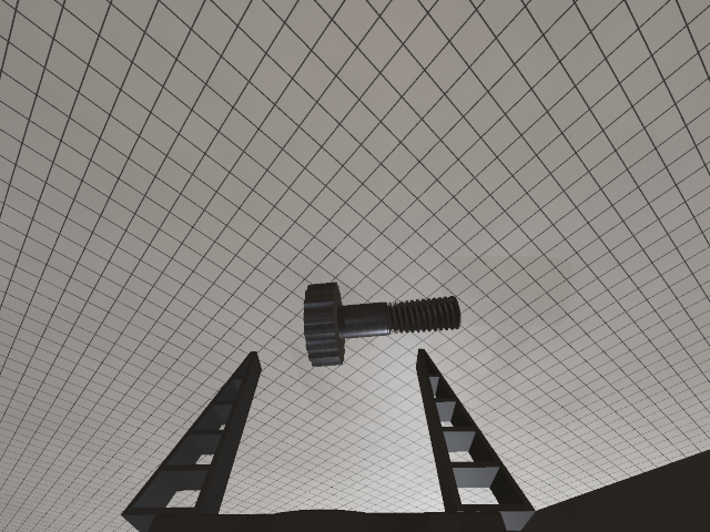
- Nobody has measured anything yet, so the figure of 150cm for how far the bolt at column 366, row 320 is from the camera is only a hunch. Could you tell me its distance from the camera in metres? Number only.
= 0.133
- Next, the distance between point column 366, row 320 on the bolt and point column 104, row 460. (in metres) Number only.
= 0.272
